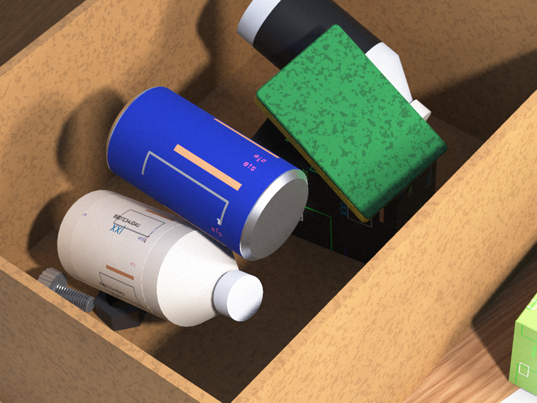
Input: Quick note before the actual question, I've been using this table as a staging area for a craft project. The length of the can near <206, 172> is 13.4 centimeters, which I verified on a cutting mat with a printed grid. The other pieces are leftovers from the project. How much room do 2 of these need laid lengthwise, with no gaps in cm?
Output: 26.8
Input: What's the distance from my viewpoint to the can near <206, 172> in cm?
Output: 101.1
